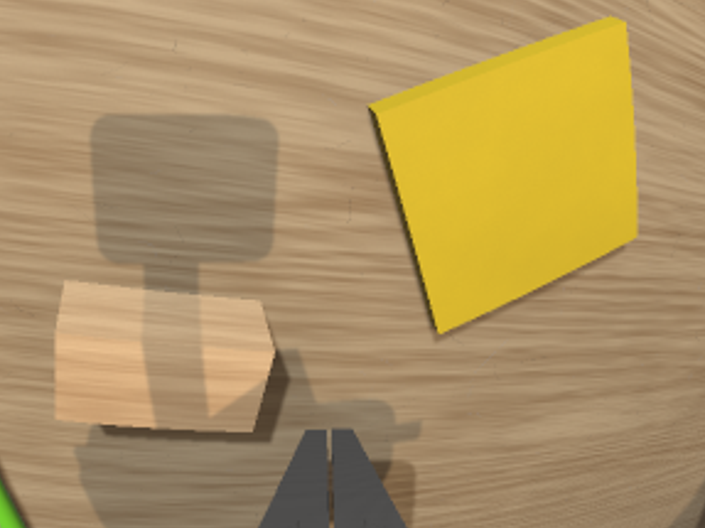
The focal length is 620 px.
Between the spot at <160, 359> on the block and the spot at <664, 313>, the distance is 224mm.
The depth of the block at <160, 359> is 164mm.
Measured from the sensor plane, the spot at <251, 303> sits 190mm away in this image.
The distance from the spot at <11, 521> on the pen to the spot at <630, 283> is 272mm.
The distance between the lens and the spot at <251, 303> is 190mm.
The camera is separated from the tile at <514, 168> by 183mm.
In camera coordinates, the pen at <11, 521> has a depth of 207mm.
